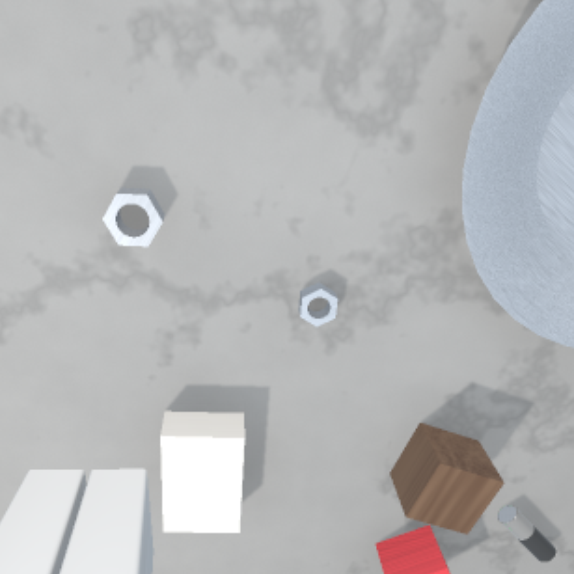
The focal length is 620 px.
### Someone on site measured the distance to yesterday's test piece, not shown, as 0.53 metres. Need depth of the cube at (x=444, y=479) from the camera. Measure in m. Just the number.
0.346

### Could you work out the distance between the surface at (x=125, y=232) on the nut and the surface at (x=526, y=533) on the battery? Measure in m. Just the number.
0.319

